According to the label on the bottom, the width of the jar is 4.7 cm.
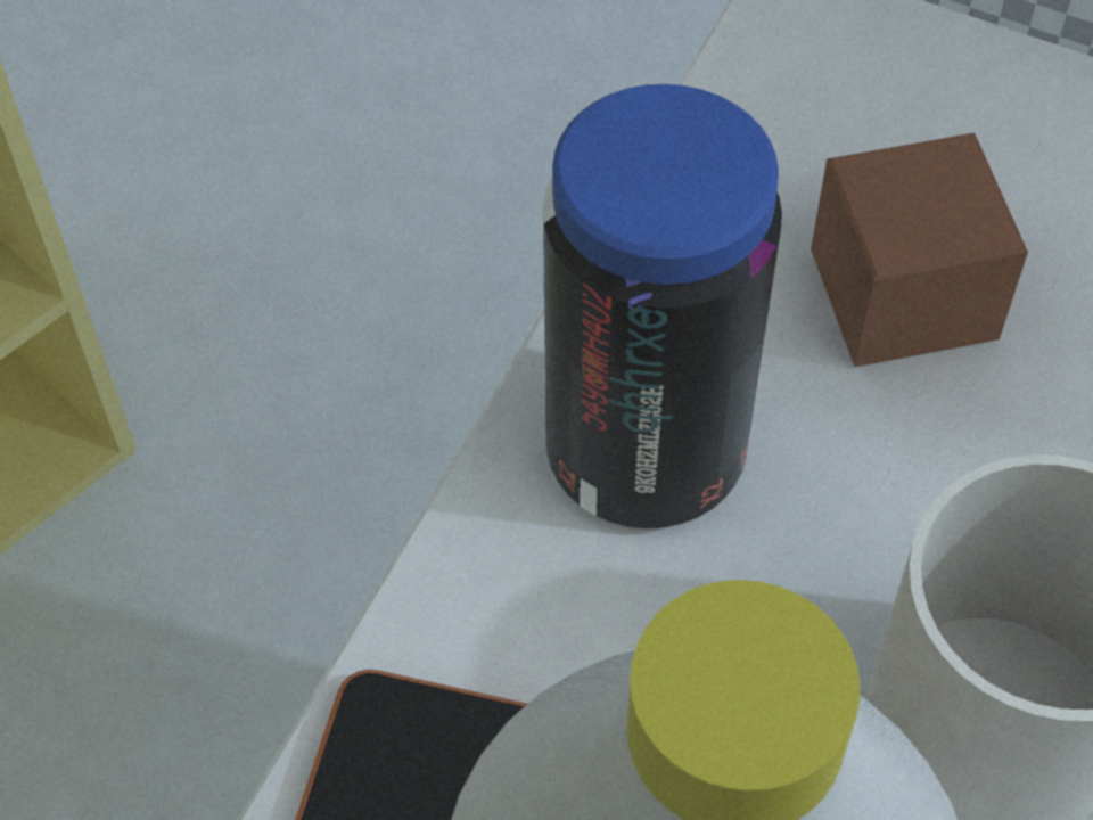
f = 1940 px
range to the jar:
38.3 cm
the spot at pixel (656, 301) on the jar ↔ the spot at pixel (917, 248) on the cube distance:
10.3 cm
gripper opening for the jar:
4.7 cm
